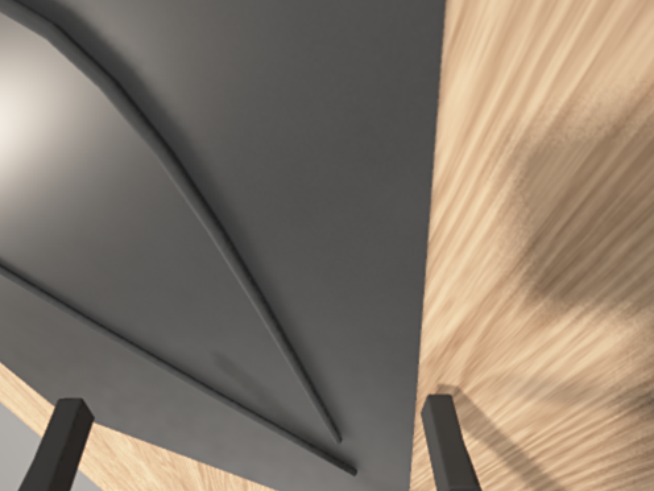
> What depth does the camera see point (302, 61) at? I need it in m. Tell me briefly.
Point (302, 61) sits about 0.071 metres away.
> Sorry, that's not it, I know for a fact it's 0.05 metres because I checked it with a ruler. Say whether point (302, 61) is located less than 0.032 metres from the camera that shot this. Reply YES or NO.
NO
